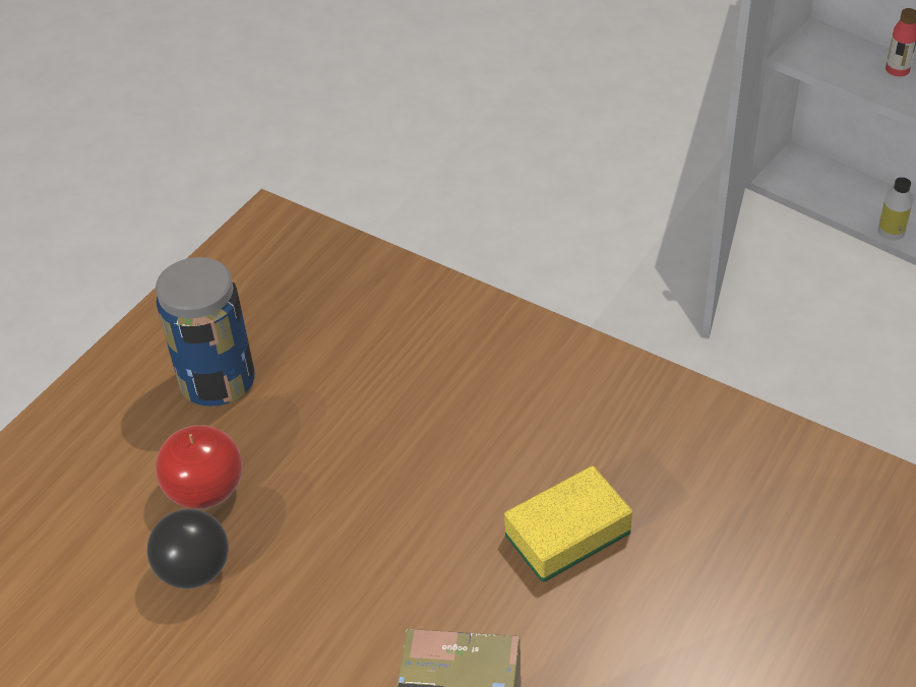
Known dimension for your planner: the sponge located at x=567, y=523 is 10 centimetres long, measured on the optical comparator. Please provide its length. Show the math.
Physical size = 10.0 cm, as given
There's nothing to calculate: the length is 10.0 cm.
